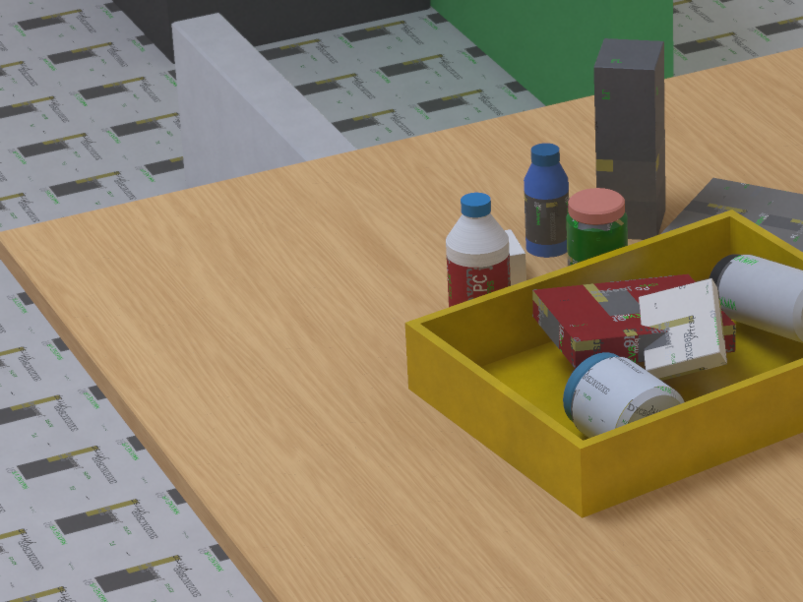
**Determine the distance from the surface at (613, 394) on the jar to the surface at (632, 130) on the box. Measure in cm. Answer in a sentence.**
The direct distance between the surface at (613, 394) on the jar and the surface at (632, 130) on the box works out to 47 cm.

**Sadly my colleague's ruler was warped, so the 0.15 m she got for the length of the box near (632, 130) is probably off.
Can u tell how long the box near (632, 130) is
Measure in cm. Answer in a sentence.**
The longest visible dimension of the box near (632, 130) is 21 cm.

